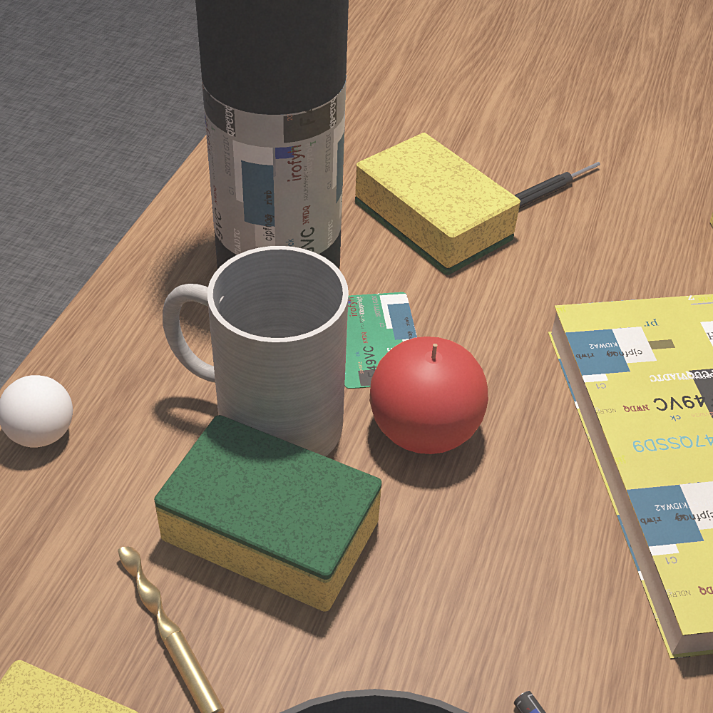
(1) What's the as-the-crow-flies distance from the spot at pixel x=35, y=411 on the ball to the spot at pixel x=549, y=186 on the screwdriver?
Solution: 42.7 centimeters.
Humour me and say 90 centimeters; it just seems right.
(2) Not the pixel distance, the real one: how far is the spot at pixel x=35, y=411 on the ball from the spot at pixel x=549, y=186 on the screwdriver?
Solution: 42.7 centimeters.
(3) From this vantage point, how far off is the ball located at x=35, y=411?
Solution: 59.3 centimeters.
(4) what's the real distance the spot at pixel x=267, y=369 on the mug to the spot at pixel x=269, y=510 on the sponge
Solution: 7.5 centimeters.
